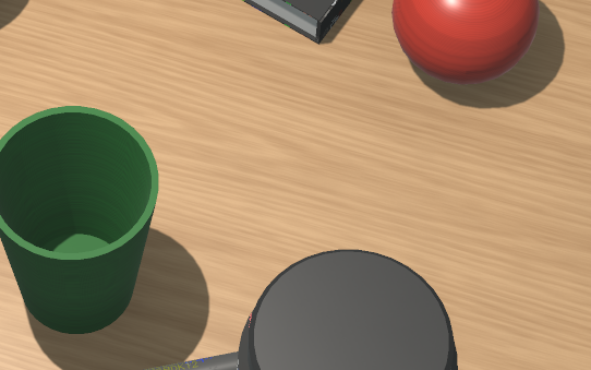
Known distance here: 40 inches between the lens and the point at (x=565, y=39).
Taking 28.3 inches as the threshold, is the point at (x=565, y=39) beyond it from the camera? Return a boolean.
True
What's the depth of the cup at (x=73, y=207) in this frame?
37.5 inches.
